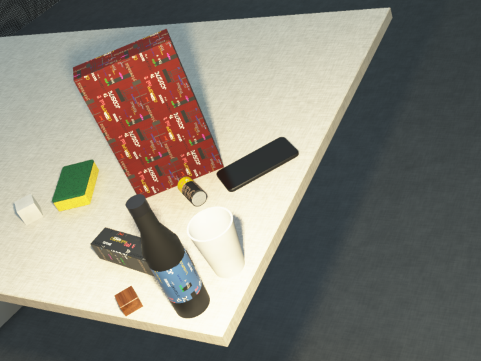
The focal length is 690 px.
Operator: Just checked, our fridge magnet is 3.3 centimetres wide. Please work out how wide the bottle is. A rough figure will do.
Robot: 6 centimetres
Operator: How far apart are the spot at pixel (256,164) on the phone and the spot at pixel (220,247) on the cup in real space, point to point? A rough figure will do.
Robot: 29 centimetres
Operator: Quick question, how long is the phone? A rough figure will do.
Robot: 15 centimetres
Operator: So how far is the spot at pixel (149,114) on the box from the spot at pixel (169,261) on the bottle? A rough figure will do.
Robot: 35 centimetres
